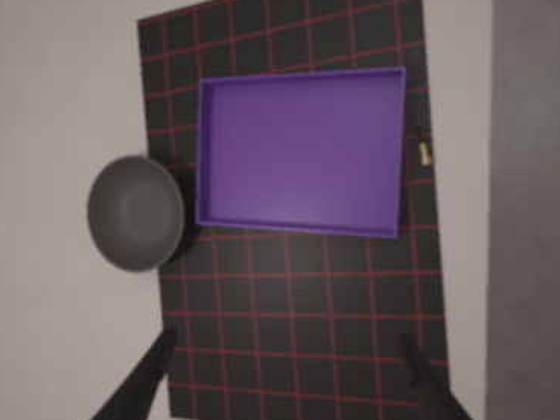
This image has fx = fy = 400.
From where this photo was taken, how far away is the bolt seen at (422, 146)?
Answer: ~33.2 centimeters
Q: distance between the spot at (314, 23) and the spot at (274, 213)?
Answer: ~18 centimeters
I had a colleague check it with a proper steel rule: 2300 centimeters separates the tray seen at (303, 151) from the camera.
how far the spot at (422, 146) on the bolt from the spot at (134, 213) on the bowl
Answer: ~30.3 centimeters
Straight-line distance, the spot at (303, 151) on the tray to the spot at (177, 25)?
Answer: ~19.3 centimeters
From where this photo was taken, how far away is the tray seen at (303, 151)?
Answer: About 37.1 centimeters, going by the photo. Is 2300 centimeters a typo?
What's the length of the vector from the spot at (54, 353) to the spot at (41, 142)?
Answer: ~26.1 centimeters
